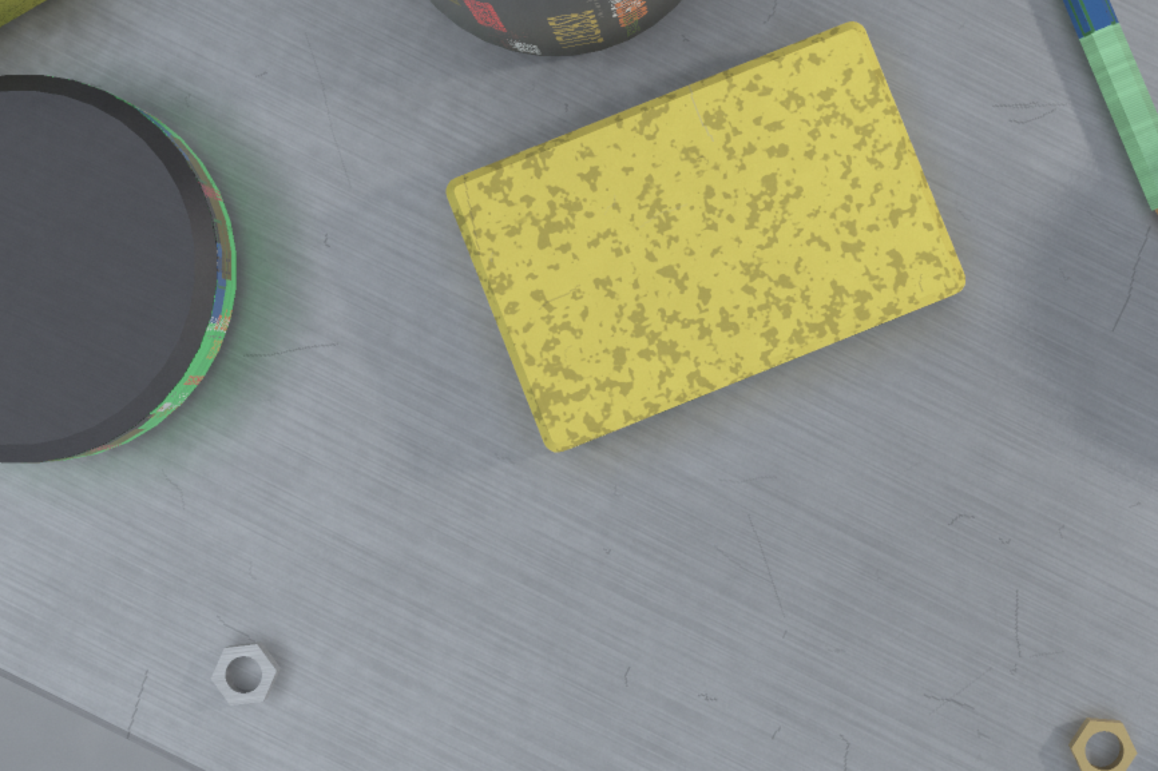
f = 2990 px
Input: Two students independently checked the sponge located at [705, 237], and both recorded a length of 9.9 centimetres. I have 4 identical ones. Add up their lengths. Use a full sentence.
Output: It works out to 39.6 centimetres.
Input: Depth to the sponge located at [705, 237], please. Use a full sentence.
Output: Along the camera's viewing axis, the sponge located at [705, 237] is 65.6 centimetres out.
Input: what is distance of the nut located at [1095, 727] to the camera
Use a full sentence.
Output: Seen from the camera, the nut located at [1095, 727] lies at a depth of 67.2 centimetres.
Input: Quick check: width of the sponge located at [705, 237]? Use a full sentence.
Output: The true width of the sponge located at [705, 237] is 6.4 centimetres.
